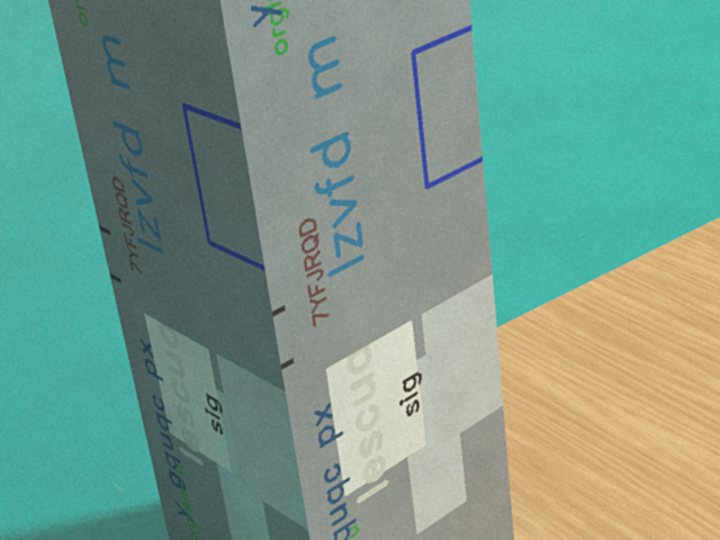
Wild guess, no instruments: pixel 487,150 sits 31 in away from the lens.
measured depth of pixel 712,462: 17.8 in
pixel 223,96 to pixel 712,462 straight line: 8.6 in
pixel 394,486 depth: 14.9 in
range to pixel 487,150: 26.6 in
